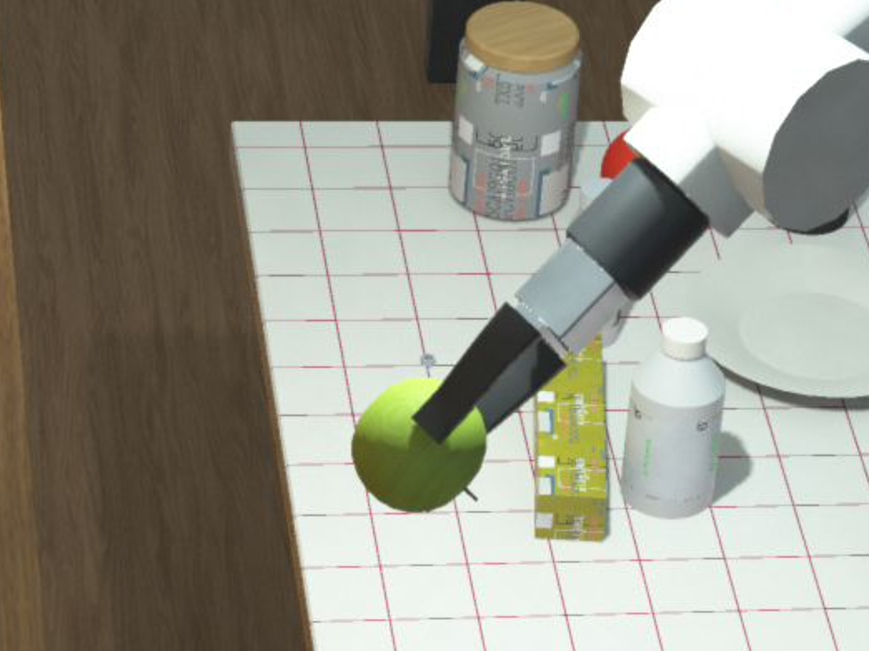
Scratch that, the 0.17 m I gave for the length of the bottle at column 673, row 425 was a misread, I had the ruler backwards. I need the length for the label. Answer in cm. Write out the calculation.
Depth ≈ 315.8 cm
Endpoints: (663, 518), (686, 318)
Apparent size = sqrt((686 - 663)^2 + (518 - 318)^2) = 201 px
Focal length ≈ 4750 px
True size = depth * apparent size / focal length = 315.8 * 201 / 4750 = 13.4 cm
